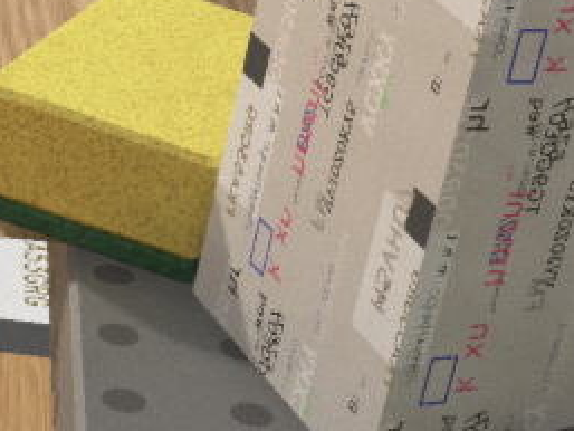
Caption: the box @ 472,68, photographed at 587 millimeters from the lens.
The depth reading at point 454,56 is 594 millimeters.
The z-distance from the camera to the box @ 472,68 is 587 millimeters.
